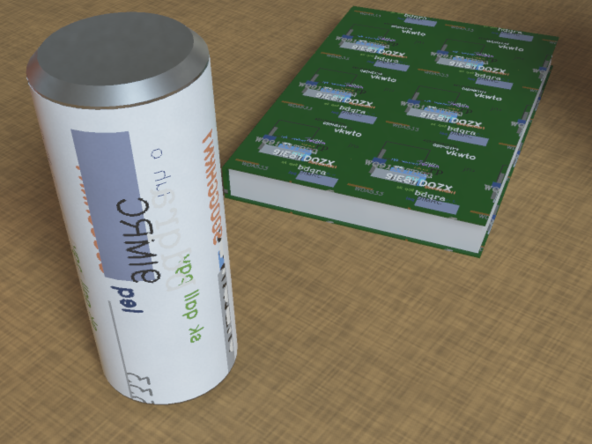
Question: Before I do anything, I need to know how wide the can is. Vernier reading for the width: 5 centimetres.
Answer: Measured across, the can comes to 5 centimetres.

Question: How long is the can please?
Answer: The overall length of the can works out to 13.6 centimetres.

